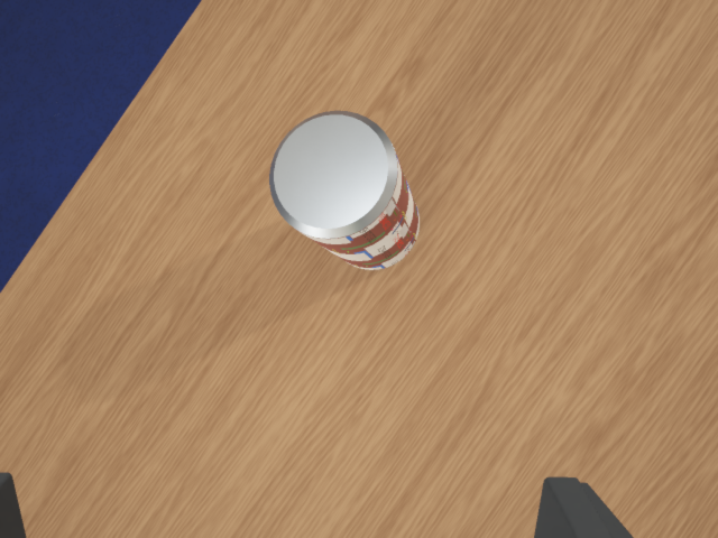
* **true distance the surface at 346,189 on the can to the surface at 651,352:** 22.2cm
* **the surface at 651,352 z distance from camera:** 32.1cm
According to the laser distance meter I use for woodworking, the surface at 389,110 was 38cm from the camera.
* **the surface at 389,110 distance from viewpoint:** 38cm
